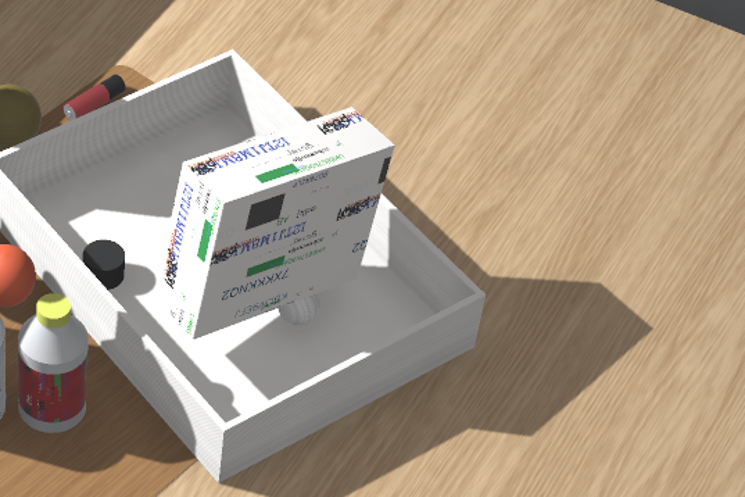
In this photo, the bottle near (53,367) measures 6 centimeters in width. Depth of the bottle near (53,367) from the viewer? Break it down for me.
True size: about 6.0 cm (given)
Opposite edges: (18, 363), (86, 363)
Size in the image = 86 - 18 = 68 px
Focal length: about 2320 px
Depth = focal length * true size / size in the image = 2320 * 6.0 / 68 = 204.7 cm
